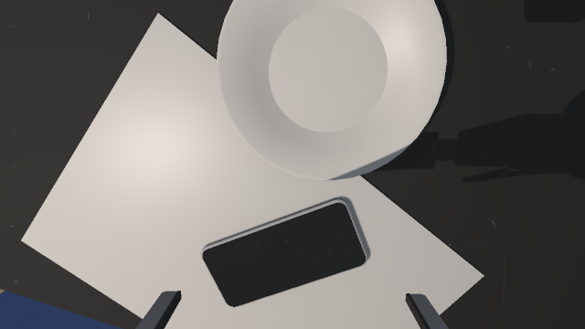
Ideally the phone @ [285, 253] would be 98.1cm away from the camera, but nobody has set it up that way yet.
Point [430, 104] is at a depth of 21.2cm.
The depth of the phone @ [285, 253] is 26.2cm.
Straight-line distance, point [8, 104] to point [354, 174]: 30.7cm.
